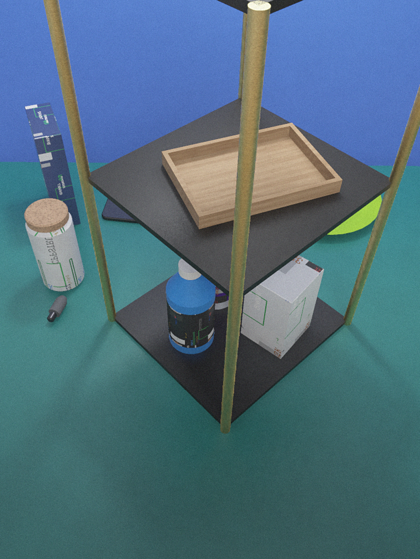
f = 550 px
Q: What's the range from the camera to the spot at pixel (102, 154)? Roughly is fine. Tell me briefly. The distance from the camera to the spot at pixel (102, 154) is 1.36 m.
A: The spot at pixel (102, 154) is at a depth of 1.36 m.
